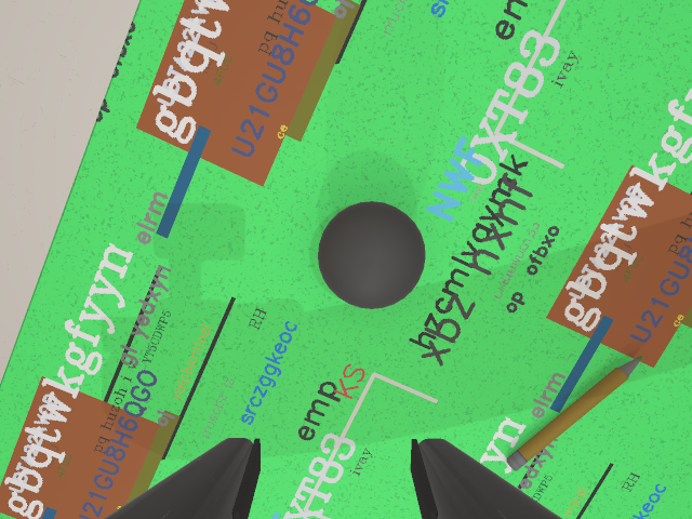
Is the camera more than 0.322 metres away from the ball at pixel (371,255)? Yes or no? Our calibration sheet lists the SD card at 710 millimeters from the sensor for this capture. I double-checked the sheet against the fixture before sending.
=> no
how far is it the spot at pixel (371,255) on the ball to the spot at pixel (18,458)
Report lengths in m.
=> approx. 0.312 metres
